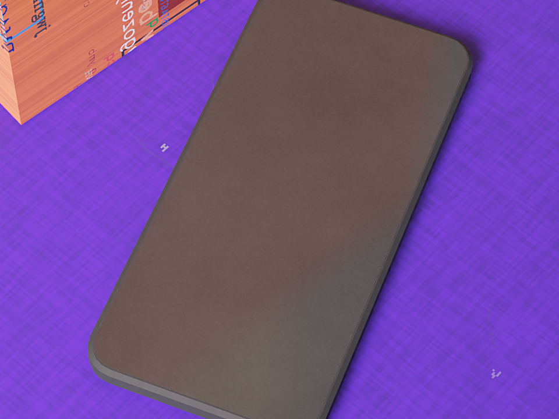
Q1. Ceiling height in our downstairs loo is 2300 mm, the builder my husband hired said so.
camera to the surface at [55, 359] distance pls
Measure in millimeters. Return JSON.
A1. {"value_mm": 618}

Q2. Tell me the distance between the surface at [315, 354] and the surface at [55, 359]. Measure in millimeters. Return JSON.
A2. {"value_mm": 80}

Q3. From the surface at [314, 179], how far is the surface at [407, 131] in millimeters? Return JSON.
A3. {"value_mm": 35}

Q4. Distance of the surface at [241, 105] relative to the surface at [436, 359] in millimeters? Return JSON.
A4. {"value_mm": 107}

